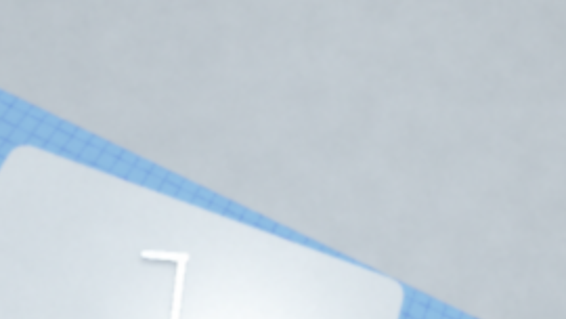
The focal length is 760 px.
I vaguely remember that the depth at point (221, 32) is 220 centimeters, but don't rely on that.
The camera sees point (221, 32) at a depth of 135 centimeters.
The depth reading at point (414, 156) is 130 centimeters.
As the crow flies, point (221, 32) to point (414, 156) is 41 centimeters.
